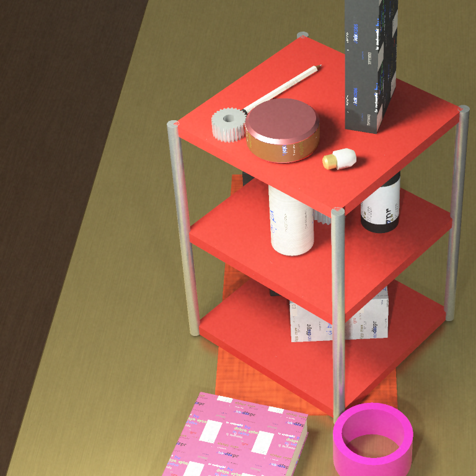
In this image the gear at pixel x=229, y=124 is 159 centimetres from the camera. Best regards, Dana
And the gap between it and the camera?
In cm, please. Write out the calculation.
Distance ≈ 159.0 cm (given)
There's nothing to calculate: the depth is 159.0 cm.
